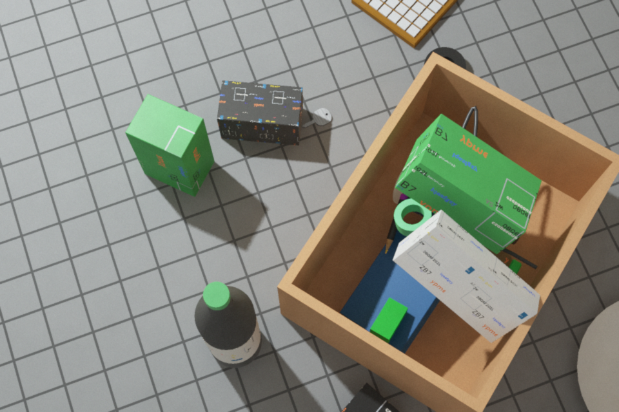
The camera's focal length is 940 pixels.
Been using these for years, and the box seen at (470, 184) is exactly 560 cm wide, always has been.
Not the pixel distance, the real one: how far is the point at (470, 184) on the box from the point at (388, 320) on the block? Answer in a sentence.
It's about 22.2 cm.
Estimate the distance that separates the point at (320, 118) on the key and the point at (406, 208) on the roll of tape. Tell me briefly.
Approximately 24.4 cm.
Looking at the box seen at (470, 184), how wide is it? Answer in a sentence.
I think there's been a mix-up: it looks like 10.9 cm, not 560 cm.
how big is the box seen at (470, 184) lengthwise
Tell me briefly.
close to 17.8 cm
